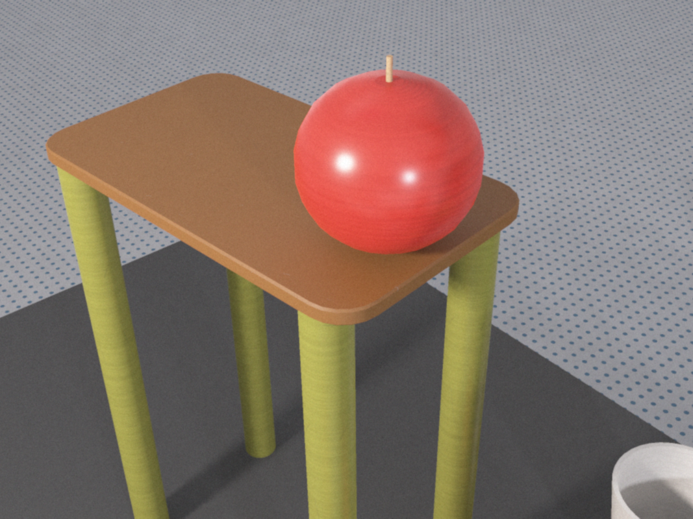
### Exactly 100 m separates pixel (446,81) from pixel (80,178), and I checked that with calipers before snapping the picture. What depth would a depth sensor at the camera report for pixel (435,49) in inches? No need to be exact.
~124 in

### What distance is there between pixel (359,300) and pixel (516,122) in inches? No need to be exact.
~95 in

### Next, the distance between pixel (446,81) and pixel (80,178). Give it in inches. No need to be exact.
About 101 in, going by the photo. Is 100 m a typo?

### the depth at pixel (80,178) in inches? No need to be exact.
~18 in

